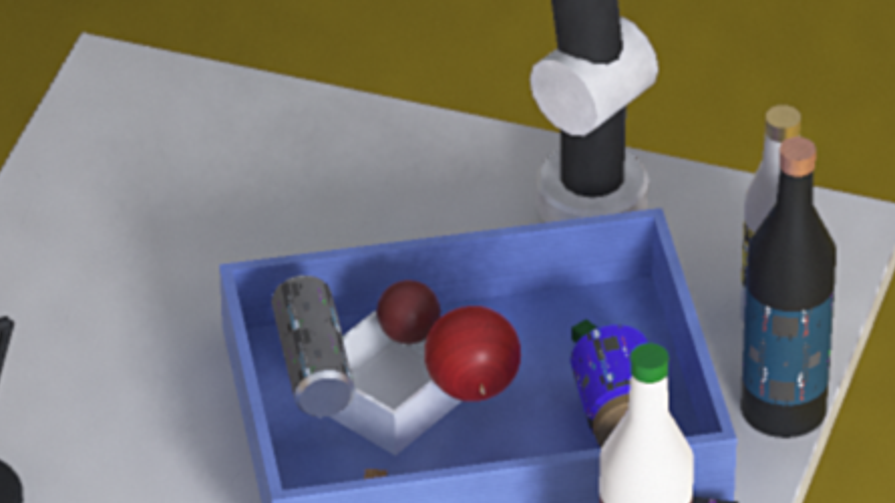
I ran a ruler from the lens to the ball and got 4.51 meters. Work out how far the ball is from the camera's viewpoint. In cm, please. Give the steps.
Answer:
Depth ≈ 451.0 cm, as given
There's nothing to calculate: the depth is 451.0 cm.
